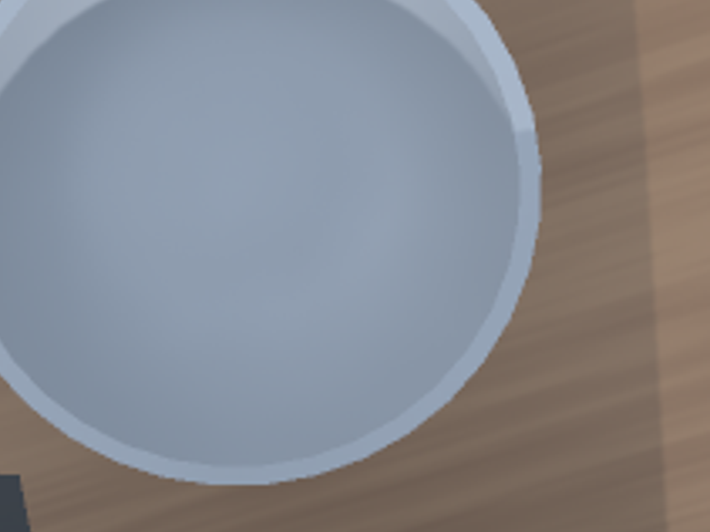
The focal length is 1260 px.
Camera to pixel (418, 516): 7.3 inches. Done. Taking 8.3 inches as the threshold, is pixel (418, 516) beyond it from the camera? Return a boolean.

false

